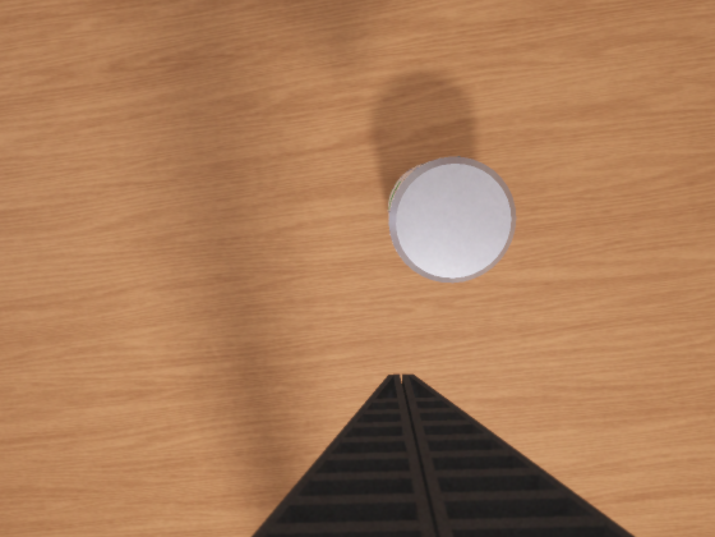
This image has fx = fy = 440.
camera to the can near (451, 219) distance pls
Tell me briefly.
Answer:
Roughly 0.254 m from the viewpoint.
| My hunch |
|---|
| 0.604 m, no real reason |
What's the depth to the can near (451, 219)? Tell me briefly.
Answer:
Around 0.254 m.
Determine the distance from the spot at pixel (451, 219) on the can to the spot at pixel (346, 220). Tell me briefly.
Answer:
About 0.131 m, straight-line.
